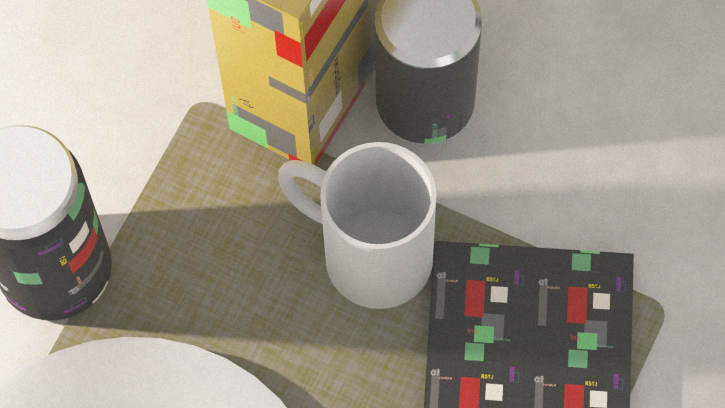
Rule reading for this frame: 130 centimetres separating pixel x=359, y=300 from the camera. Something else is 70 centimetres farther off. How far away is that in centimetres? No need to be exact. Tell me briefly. Going by the figure you gave, it's 200 centimetres.
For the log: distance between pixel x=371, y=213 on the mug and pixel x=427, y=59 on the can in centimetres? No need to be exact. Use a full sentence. The Euclidean distance from pixel x=371, y=213 on the mug to pixel x=427, y=59 on the can measures 13 centimetres.
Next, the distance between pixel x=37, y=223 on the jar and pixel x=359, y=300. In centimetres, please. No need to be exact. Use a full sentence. The direct distance between pixel x=37, y=223 on the jar and pixel x=359, y=300 works out to 23 centimetres.
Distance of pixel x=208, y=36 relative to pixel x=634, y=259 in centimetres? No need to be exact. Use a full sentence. Measured in 3D, the distance from pixel x=634, y=259 to pixel x=208, y=36 is 33 centimetres.
